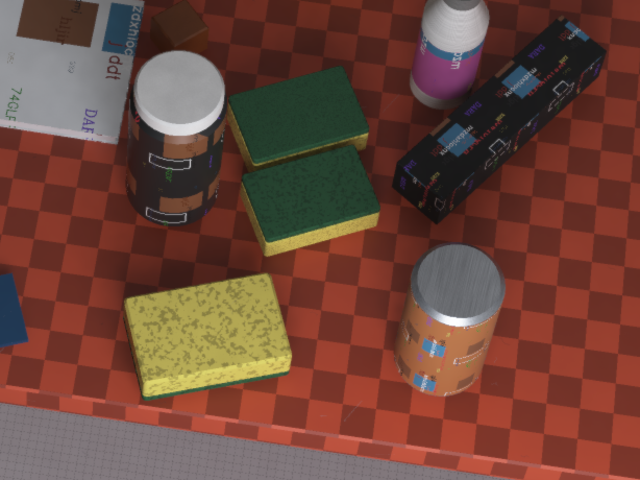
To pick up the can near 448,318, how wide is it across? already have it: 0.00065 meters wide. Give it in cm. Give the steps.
0.00065 meters can't be right, so I'll go by the picture.
Depth: about 196.2 cm
Edge pixels: (404, 305), (492, 332)
Size in the image = sqrt((492 - 404)^2 + (332 - 305)^2) = 92 px
Focal length: about 2810 px
Physical size = depth * size in the image / focal length = 196.2 * 92 / 2810 = 6.4 cm
